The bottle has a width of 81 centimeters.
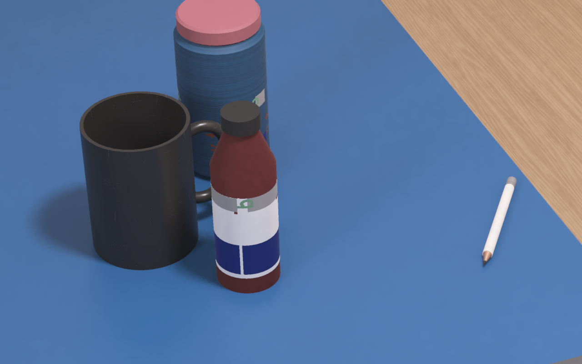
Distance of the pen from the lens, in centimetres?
140 centimeters
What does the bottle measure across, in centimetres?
Roughly 5 centimeters. The 81 centimeters figure must have the wrong number or unit.
